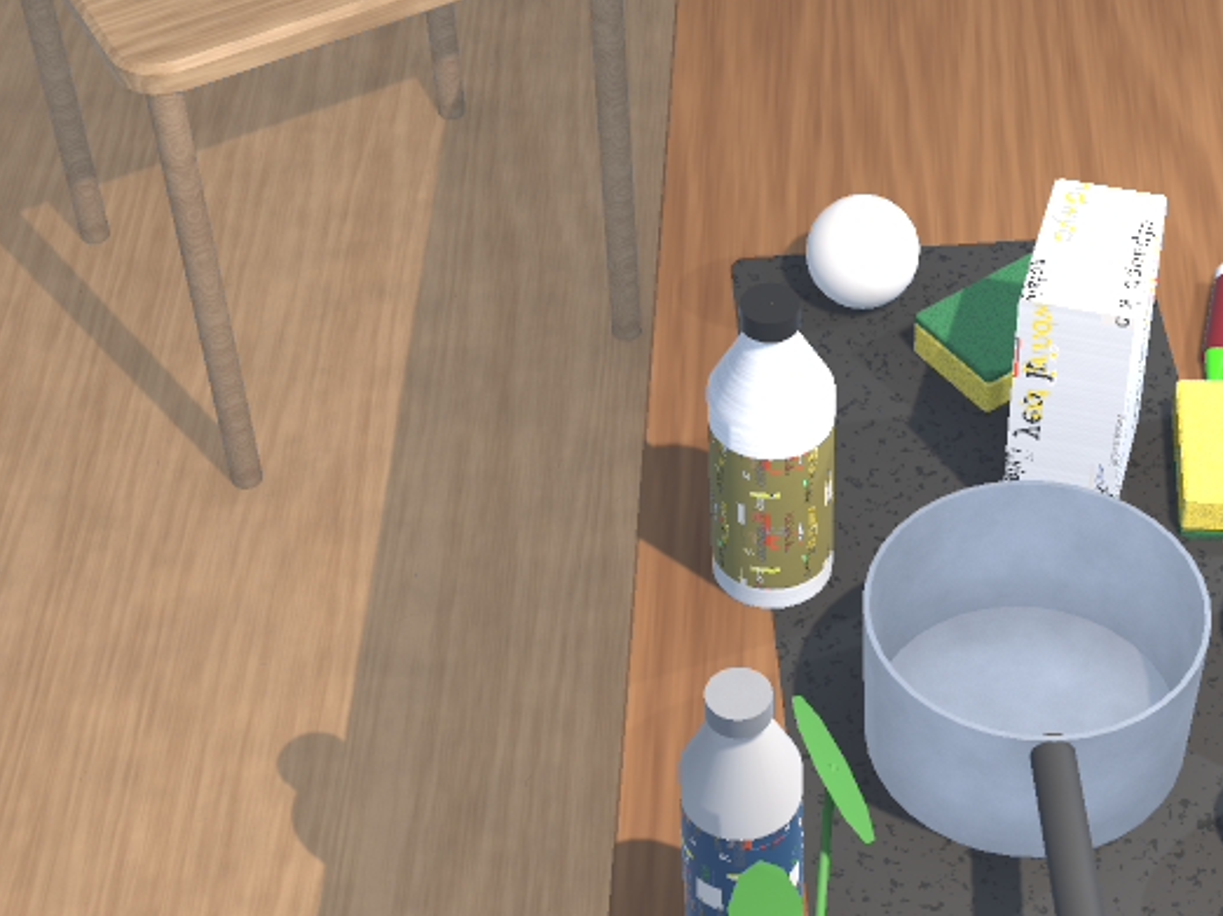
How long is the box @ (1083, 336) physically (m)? 0.16
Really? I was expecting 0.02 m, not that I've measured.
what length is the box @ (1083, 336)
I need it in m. 0.16
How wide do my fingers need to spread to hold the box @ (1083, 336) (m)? 0.07
